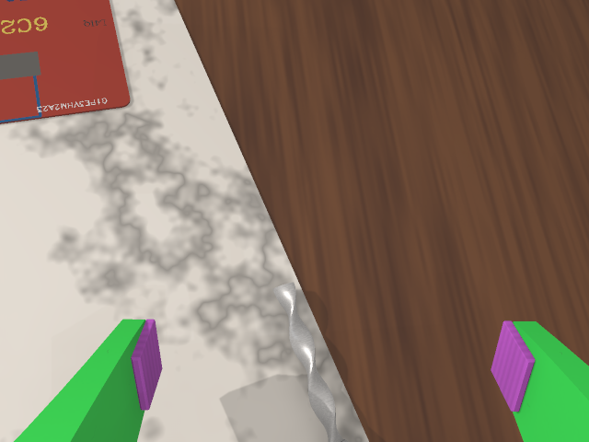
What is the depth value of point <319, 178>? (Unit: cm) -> 17.7 cm
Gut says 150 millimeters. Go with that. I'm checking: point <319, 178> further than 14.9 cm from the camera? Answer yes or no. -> Yes
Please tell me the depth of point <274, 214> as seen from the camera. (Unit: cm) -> 16.9 cm
